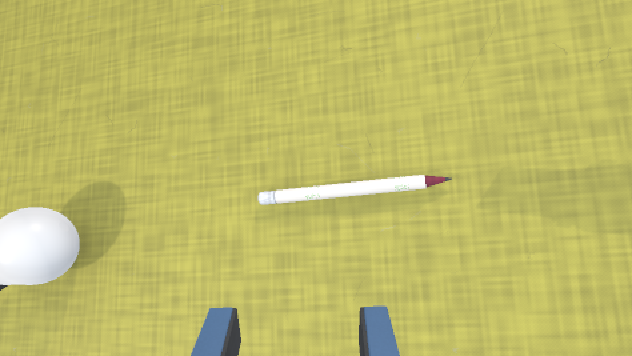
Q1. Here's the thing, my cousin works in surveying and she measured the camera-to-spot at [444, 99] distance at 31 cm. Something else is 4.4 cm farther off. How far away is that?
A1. 35.4 cm

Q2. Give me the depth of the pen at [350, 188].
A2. 30.6 cm

